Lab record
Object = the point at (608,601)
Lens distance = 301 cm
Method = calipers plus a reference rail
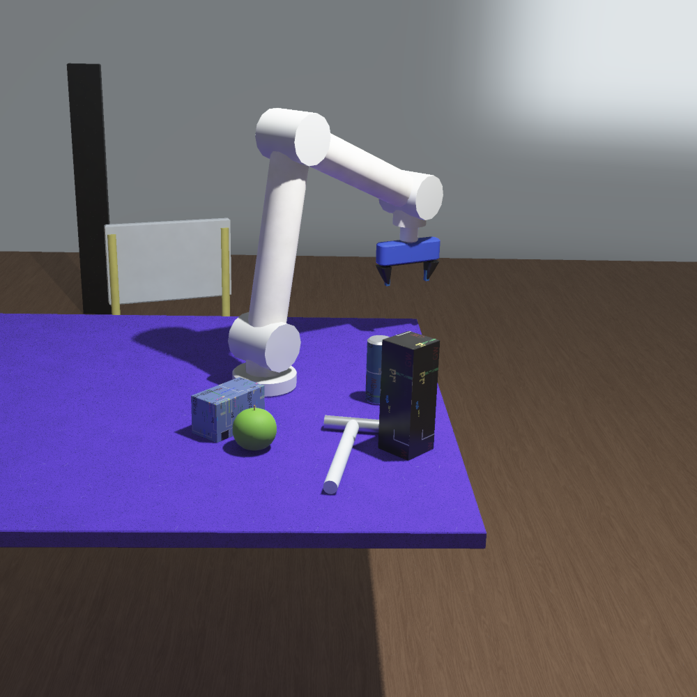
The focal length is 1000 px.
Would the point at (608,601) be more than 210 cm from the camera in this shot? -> yes
